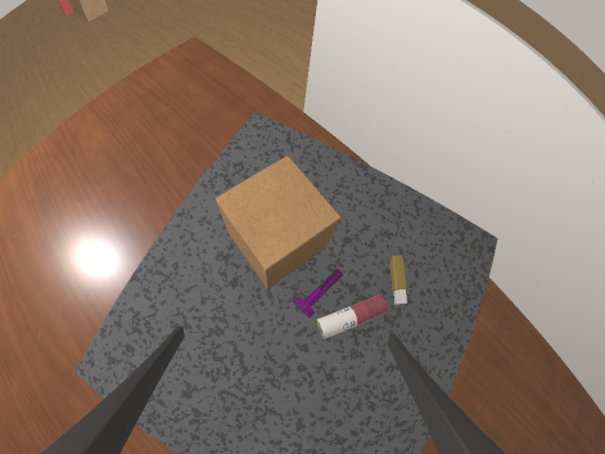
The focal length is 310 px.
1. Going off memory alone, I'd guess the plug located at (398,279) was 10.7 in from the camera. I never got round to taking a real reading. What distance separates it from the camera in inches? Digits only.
12.5
